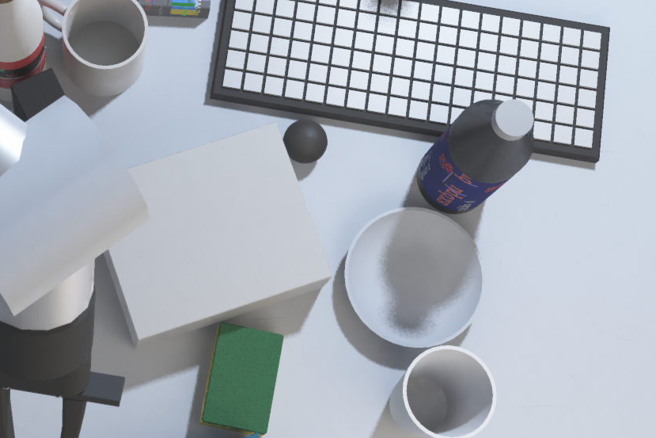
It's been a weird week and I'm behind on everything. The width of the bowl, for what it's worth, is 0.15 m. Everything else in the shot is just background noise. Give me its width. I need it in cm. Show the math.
True span ≈ 15.0 cm (from the question)
So the width is 15.0 cm.
